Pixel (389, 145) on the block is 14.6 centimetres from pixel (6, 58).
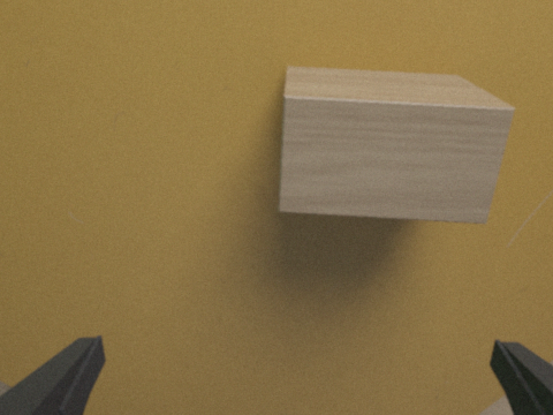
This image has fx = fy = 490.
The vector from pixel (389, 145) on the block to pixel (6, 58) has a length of 14.6 centimetres.
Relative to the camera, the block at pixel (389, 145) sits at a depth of 13.7 centimetres.
